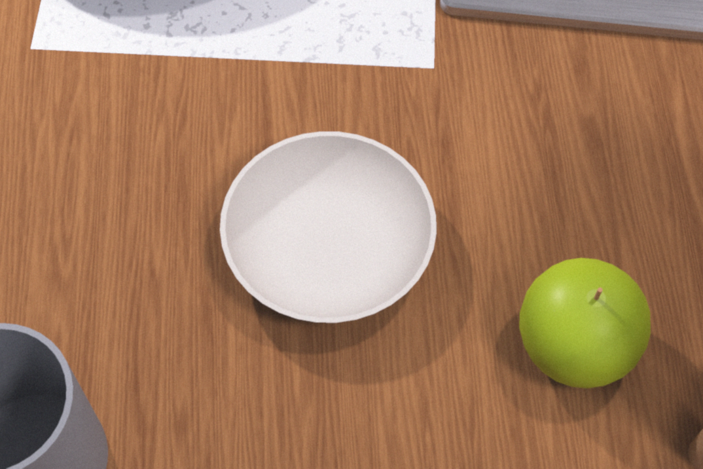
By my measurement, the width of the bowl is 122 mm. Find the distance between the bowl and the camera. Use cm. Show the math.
Actual size = 12.2 cm (given)
Edge pixels: (220, 226), (435, 226)
Apparent size = 435 - 220 = 215 px
Focal length: about 1170 px
Depth = focal length * actual size / apparent size = 1170 * 12.2 / 215 = 66.4 cm
